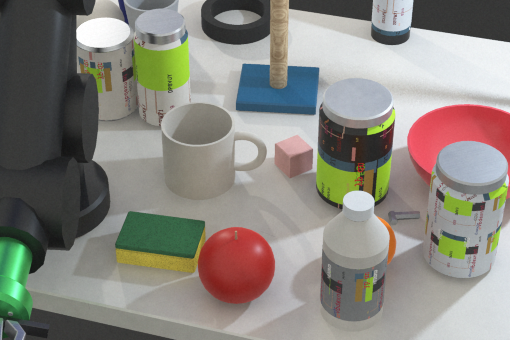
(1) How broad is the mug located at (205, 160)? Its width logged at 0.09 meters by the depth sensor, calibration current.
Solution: 0.09 meters
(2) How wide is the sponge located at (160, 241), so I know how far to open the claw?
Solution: 0.05 meters
